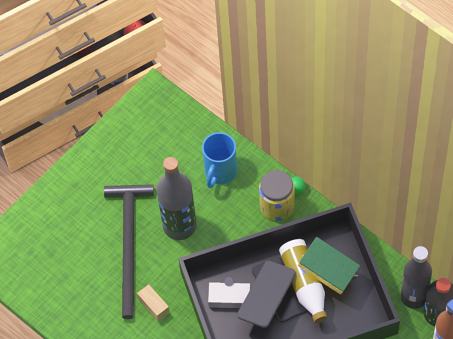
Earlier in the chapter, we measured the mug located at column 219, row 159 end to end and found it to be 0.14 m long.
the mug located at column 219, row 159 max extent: 0.14 m
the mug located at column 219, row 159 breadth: 0.08 m
